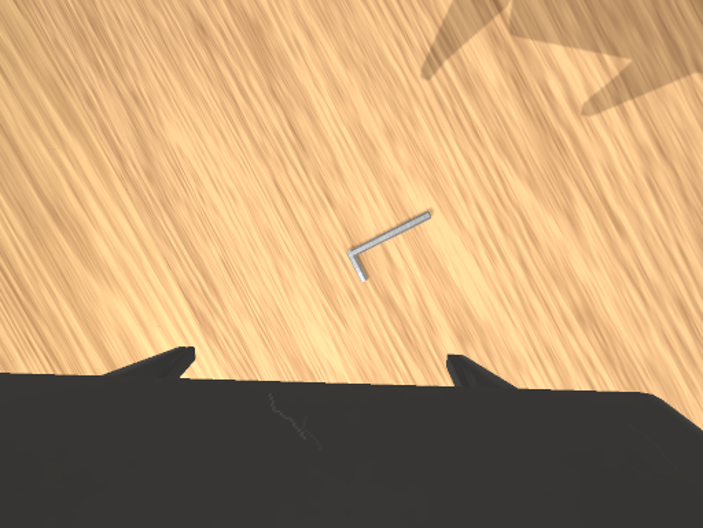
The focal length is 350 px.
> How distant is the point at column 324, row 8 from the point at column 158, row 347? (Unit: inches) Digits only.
10.7
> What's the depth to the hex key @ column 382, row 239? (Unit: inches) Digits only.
8
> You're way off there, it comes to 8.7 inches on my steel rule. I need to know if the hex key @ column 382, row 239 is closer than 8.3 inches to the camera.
no
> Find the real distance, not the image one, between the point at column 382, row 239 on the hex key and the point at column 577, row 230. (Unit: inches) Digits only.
4.3
